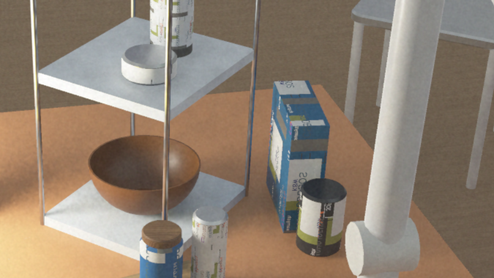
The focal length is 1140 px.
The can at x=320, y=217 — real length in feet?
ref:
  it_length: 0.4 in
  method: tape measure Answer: That 0.4 in doesn't fit this picture. I'd estimate 0.4 feet.
